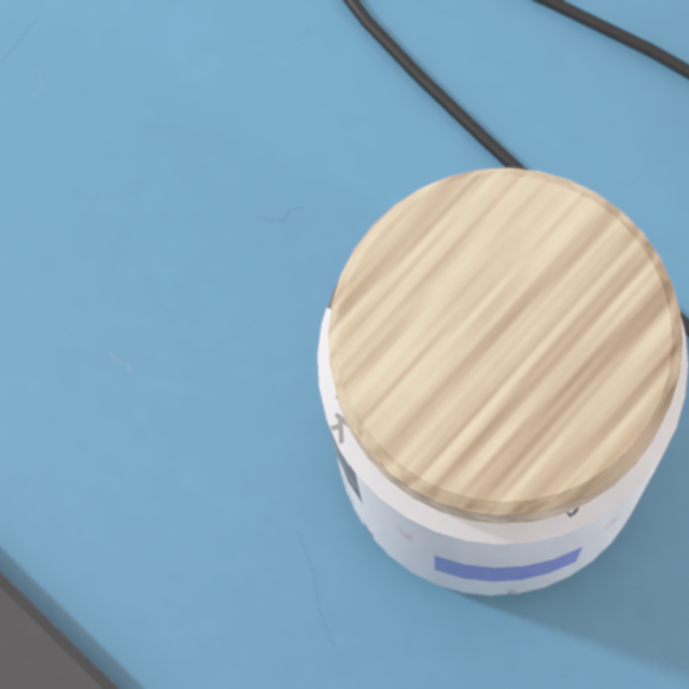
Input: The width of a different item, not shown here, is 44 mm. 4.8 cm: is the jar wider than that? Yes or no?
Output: yes
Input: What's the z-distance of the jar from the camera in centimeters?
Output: 40.6 cm
